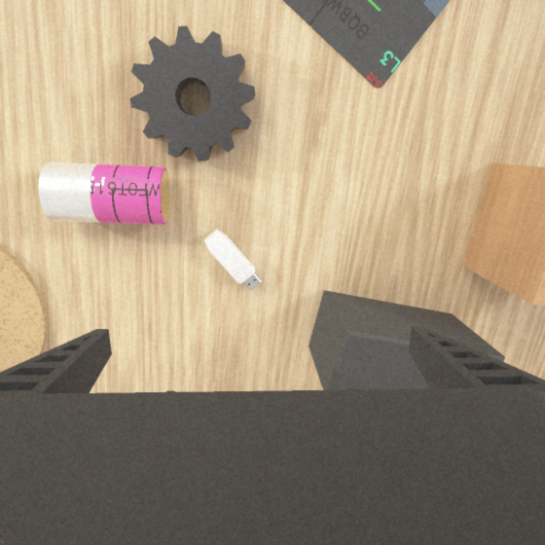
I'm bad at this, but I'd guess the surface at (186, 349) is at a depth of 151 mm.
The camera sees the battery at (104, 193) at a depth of 167 mm.
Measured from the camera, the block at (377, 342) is 170 mm away.
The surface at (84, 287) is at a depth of 206 mm.
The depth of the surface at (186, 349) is 221 mm.
